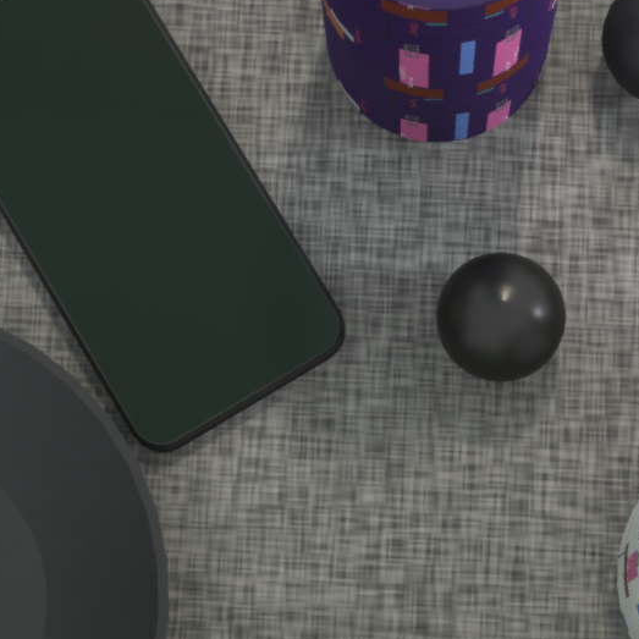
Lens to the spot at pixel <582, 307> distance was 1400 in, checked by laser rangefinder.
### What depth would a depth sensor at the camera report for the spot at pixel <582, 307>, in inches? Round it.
1400 in can't be right. It looks like about 26 in.

